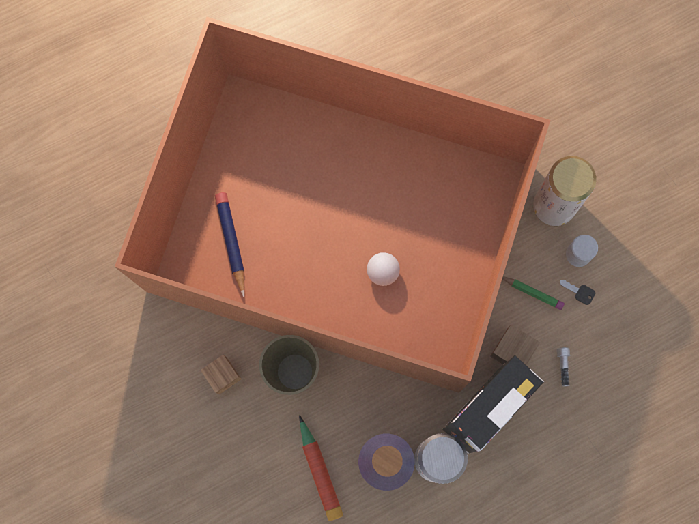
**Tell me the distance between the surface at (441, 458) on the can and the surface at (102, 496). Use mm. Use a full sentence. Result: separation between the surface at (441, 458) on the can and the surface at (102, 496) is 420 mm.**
Measured point to point, the surface at (441, 458) on the can and the surface at (102, 496) are 420 mm apart.

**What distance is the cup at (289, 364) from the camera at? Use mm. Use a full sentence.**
Seen from the camera, the cup at (289, 364) lies at a depth of 1348 mm.

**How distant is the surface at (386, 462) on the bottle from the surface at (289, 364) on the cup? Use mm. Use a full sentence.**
Between the surface at (289, 364) on the cup and the surface at (386, 462) on the bottle, the distance is 281 mm.

